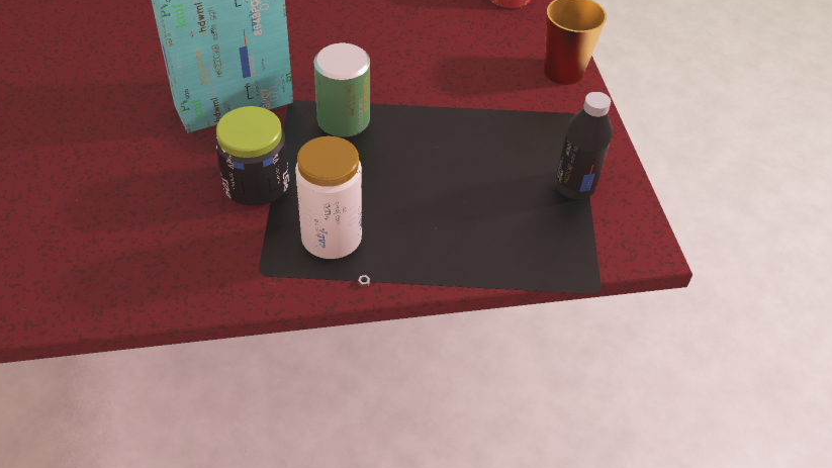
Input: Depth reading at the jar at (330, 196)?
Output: Approx. 0.998 m
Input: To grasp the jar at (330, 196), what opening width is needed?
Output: Approx. 0.072 m
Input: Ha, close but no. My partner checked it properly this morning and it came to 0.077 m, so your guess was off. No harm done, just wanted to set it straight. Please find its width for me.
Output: 0.077 m
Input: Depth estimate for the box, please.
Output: Approx. 1.21 m
